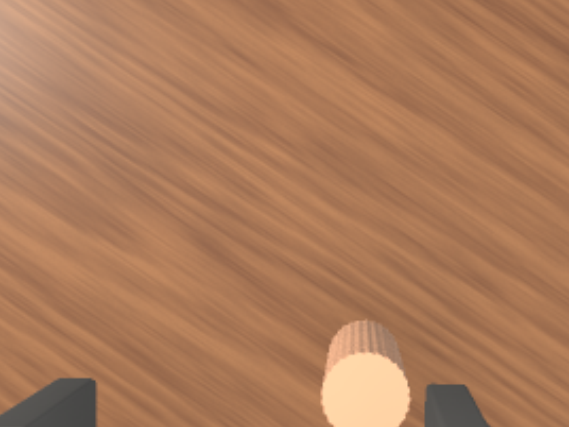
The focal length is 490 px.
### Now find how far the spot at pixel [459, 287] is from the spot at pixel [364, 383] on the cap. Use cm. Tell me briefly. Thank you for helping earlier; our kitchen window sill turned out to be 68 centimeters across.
Looks like 4 centimeters.

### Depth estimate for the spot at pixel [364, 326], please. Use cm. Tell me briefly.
I'd estimate 12 centimeters.

